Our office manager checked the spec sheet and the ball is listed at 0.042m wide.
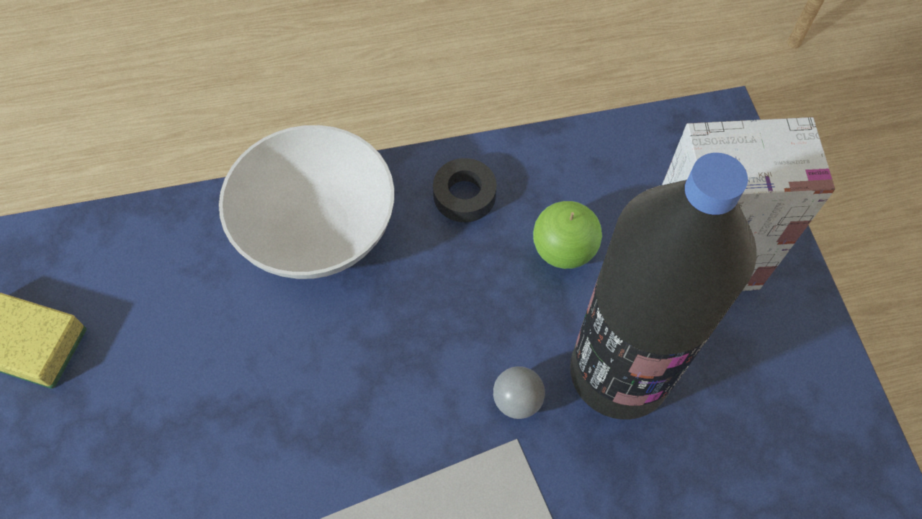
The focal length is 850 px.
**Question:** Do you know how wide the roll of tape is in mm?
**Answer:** 60 millimeters

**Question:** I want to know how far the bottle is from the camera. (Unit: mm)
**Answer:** 515 millimeters

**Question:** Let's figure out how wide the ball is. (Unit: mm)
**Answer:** 42 millimeters

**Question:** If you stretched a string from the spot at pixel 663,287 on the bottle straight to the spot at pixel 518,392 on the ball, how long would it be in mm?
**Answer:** 218 millimeters

